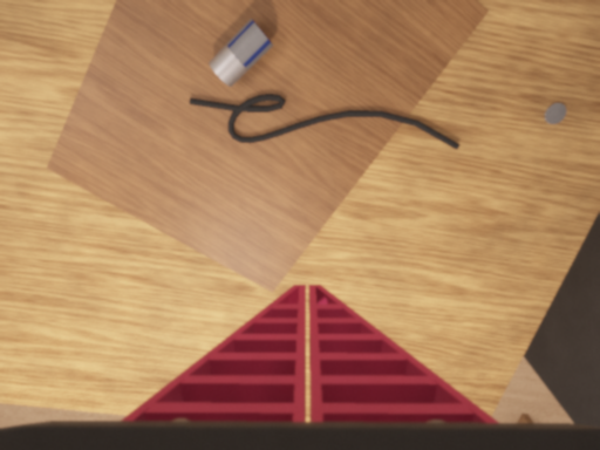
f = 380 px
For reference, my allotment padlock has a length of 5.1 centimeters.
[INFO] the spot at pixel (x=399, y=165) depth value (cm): 37
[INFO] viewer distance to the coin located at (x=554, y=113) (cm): 34.9
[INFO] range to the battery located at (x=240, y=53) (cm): 30.2
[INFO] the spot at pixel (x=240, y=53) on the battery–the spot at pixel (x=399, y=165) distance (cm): 17.8
